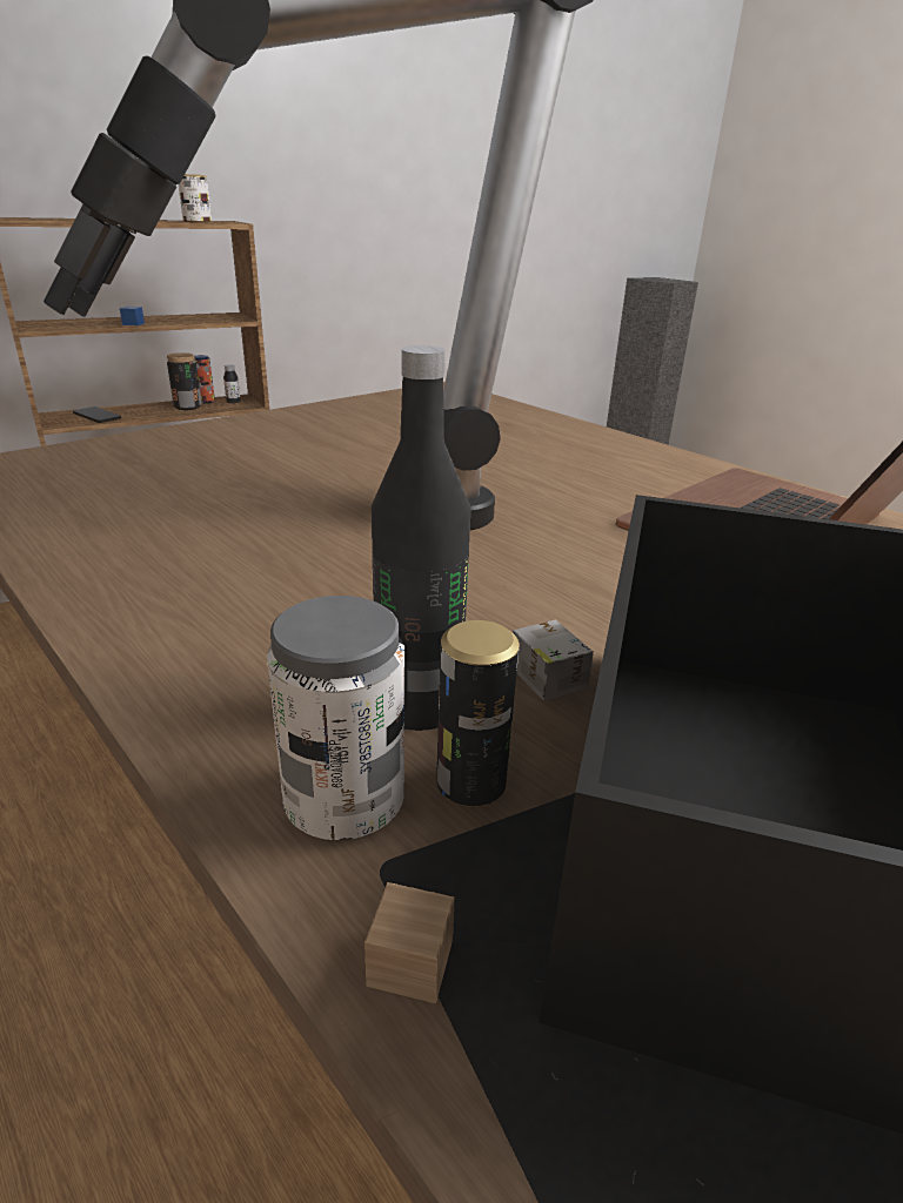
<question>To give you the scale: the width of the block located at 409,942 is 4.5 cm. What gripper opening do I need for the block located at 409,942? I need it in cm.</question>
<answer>4.5 cm</answer>
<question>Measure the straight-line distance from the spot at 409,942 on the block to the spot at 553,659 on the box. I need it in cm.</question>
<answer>30.1 cm</answer>
